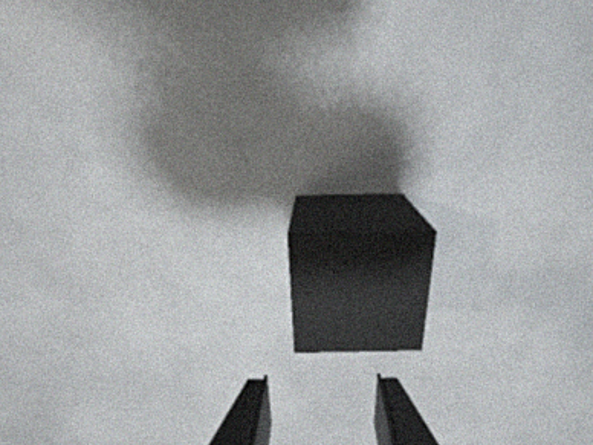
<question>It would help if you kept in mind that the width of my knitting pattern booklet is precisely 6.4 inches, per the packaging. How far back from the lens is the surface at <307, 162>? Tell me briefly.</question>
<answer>Estimated at 7.1 inches.</answer>
